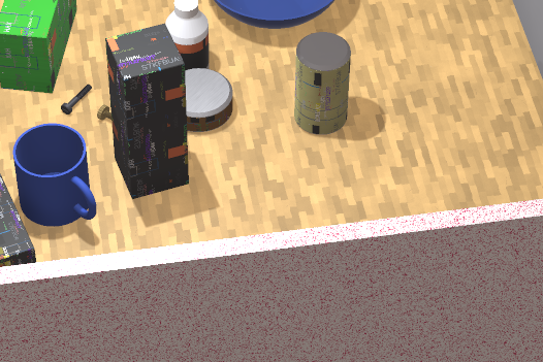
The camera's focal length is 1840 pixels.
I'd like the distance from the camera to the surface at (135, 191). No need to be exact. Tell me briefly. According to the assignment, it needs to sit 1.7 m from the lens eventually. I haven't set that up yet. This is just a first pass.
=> 2.2 m or so.
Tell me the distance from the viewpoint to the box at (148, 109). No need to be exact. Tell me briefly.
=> It's roughly 2.1 m from the lens.
